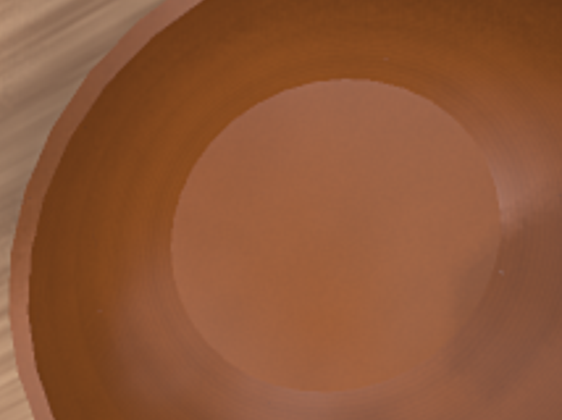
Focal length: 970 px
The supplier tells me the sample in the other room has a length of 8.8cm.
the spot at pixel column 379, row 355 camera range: 19cm
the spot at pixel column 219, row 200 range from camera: 18cm
